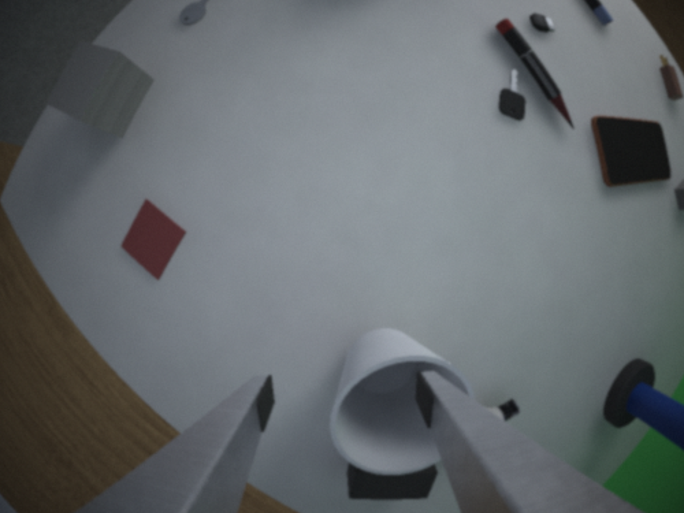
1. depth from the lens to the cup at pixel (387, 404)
223 mm.
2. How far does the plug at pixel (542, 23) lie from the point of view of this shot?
208 mm.
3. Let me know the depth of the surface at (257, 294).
231 mm.
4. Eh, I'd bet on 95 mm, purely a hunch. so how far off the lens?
231 mm.
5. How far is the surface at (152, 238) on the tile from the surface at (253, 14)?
209 mm.
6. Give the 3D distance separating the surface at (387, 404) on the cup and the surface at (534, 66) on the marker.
313 mm.
